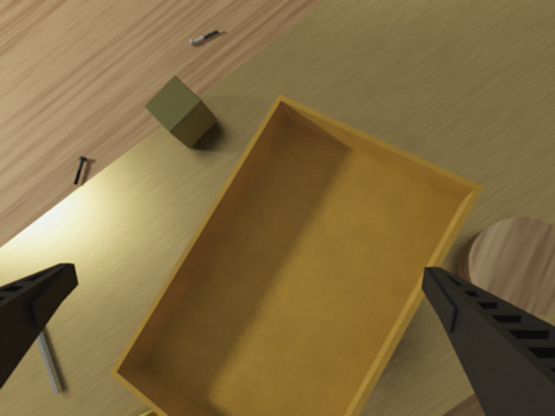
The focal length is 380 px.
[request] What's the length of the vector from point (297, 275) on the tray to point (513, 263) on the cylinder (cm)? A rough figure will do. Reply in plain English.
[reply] Straight line: 12 cm.
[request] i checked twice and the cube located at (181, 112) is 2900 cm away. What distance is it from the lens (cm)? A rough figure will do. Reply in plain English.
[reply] About 25 cm, going by the photo. Is 2900 cm a typo?
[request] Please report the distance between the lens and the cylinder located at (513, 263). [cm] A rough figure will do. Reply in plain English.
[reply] I'd estimate 19 cm.
